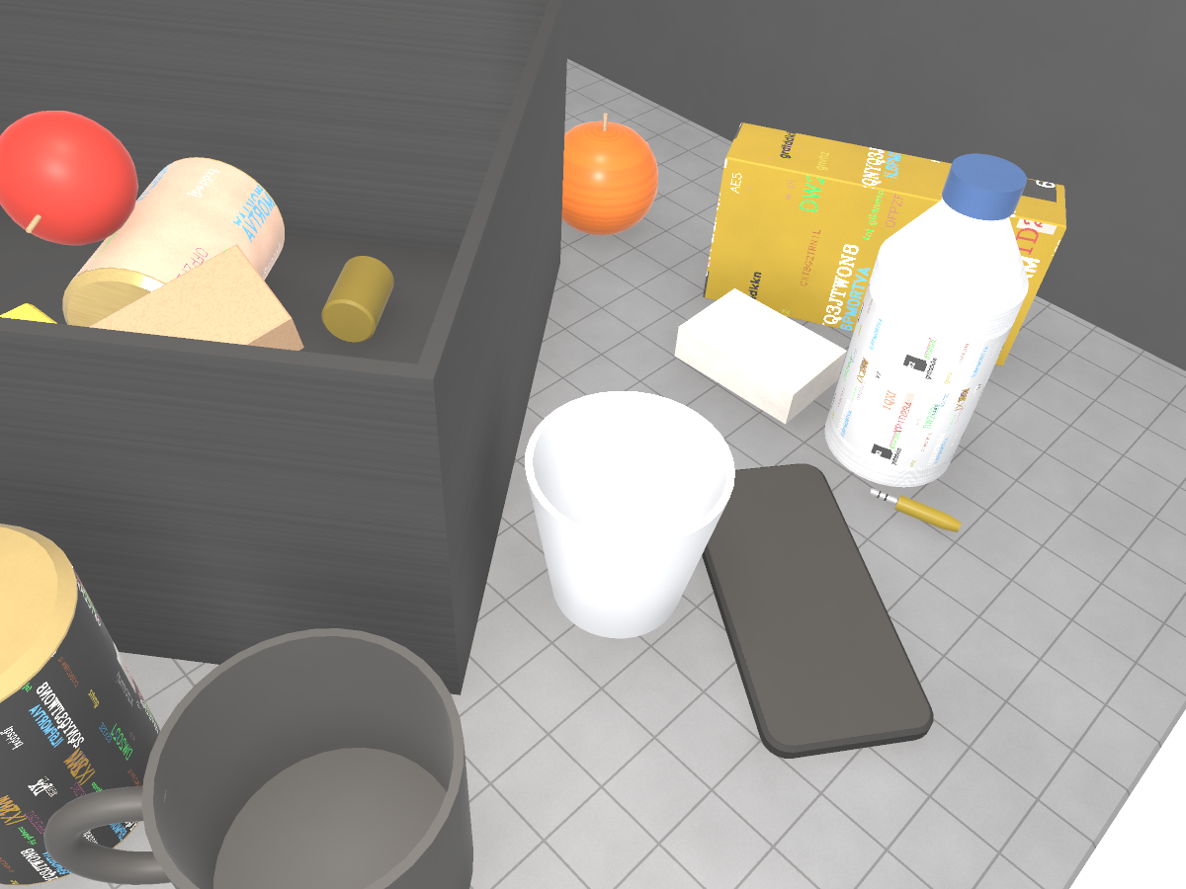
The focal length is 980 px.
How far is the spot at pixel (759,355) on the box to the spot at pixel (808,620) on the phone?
Roughly 6 inches.
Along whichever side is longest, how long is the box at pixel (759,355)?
around 3 inches
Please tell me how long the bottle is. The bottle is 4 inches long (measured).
It's 4 inches long.
